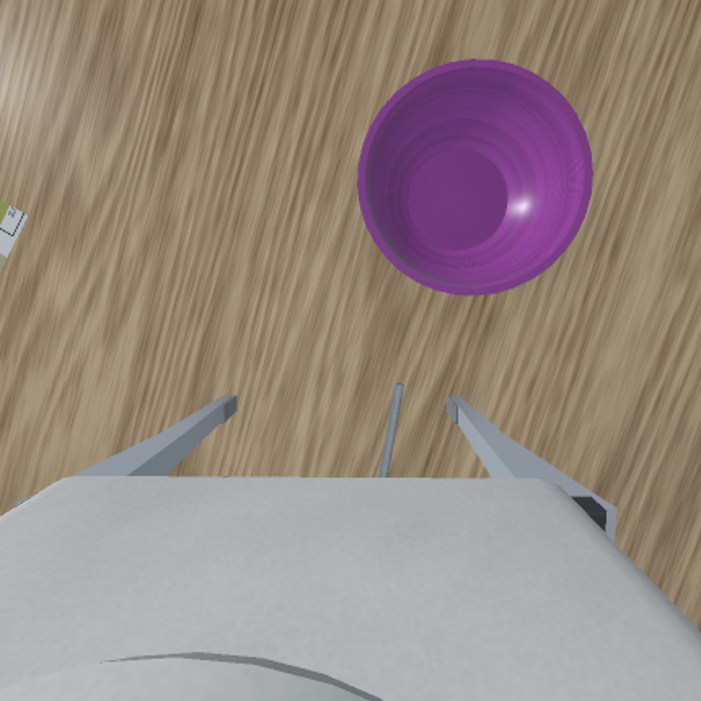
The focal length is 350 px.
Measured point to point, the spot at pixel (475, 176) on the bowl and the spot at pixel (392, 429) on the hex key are 13 centimetres apart.
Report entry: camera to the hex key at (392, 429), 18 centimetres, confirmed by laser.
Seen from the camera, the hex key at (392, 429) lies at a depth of 18 centimetres.
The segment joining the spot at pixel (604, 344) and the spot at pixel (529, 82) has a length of 12 centimetres.
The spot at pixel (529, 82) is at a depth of 13 centimetres.
